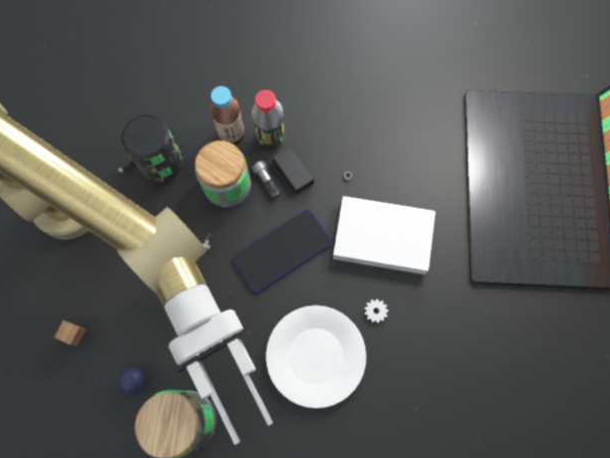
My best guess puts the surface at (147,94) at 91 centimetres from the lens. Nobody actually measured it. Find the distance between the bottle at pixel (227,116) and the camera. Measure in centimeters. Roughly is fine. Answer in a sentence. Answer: The camera is separated from the bottle at pixel (227,116) by 92 centimetres.
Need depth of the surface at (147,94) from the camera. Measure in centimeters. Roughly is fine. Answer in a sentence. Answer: The range from the camera to the surface at (147,94) is 105 centimetres.
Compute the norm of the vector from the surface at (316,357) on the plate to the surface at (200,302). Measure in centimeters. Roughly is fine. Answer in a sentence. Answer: The segment joining the surface at (316,357) on the plate and the surface at (200,302) has a length of 25 centimetres.
